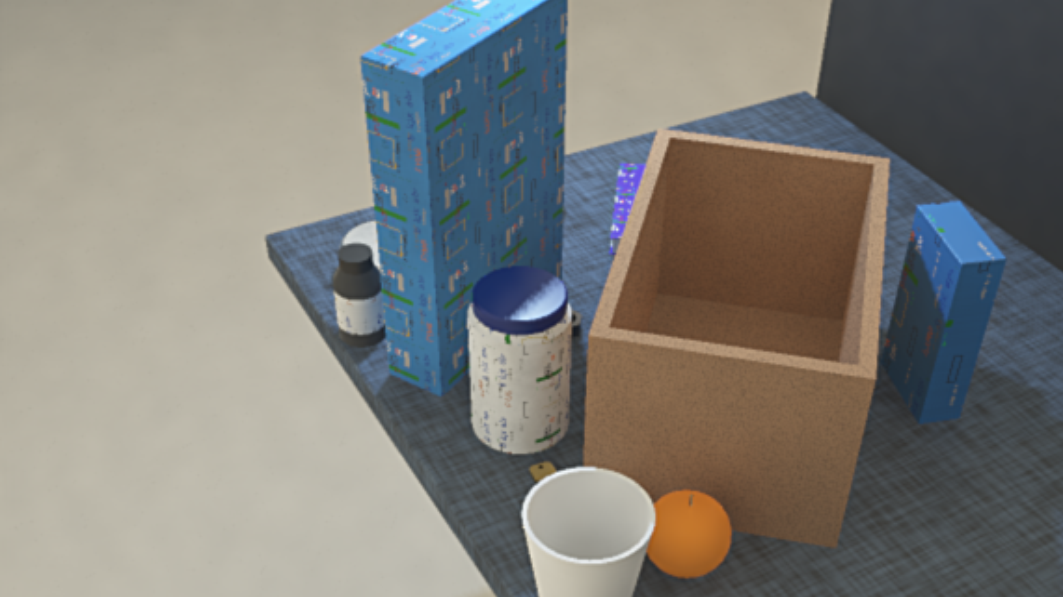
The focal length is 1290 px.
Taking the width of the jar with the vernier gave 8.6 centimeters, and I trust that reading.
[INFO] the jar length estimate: 16.9 centimeters
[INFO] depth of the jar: 110.3 centimeters
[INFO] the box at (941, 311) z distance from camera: 116 centimeters
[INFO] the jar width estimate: 8.6 centimeters
